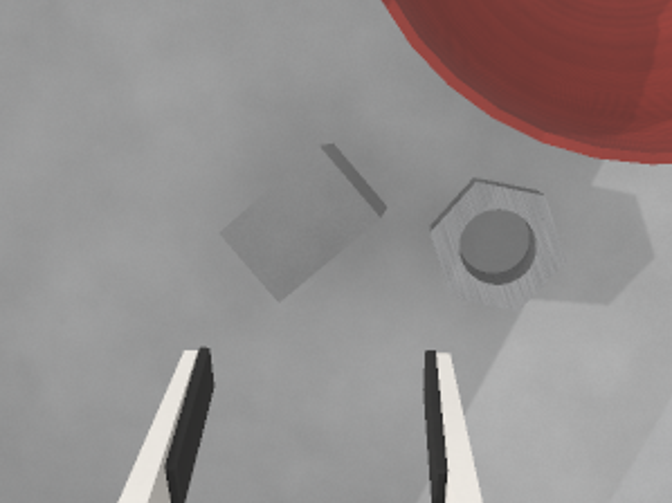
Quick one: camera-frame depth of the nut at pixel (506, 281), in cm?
25.7 centimetres
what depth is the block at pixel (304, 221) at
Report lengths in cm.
24.8 centimetres
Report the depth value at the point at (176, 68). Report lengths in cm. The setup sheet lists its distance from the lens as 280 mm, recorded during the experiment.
28 centimetres
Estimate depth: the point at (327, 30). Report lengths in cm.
27.1 centimetres
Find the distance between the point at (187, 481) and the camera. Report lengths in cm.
14 centimetres
